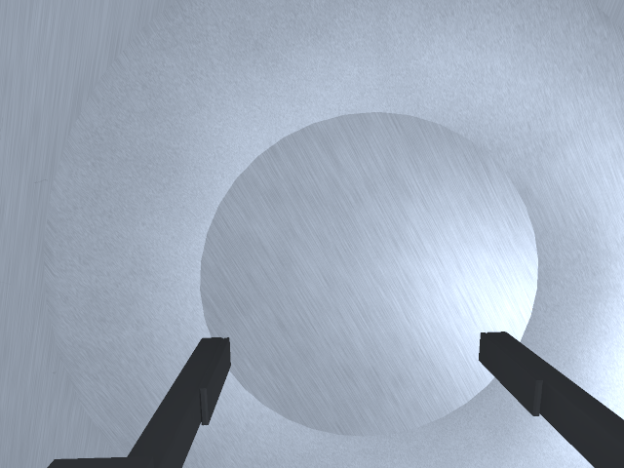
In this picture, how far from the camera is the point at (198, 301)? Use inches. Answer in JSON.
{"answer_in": 5.5}
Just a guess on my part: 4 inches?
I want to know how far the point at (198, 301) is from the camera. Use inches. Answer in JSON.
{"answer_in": 5.5}
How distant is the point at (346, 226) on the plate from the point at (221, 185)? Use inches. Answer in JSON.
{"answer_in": 2}
